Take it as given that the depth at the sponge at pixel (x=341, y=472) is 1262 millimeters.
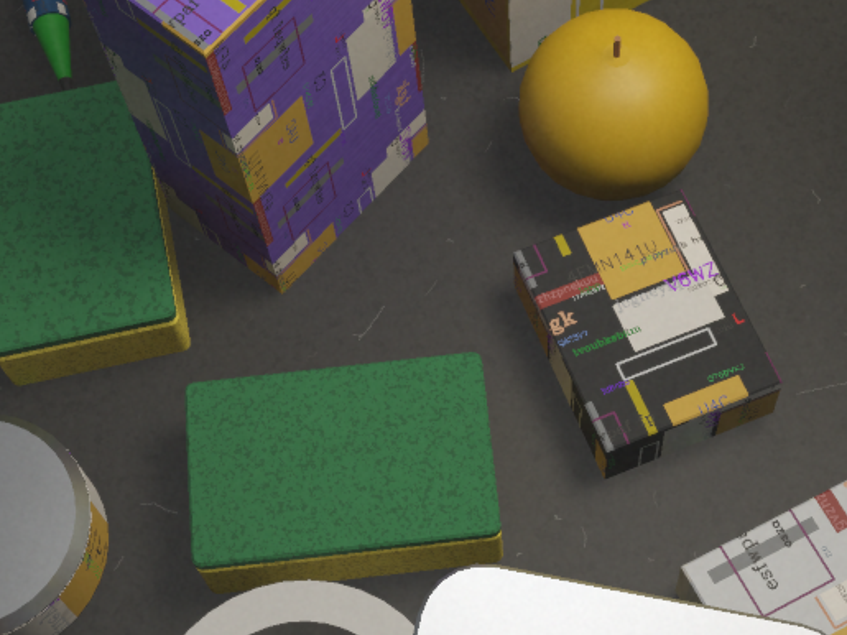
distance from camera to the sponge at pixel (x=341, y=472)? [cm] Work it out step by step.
Depth = 126.2 cm (given)
Answer: 126.2 cm
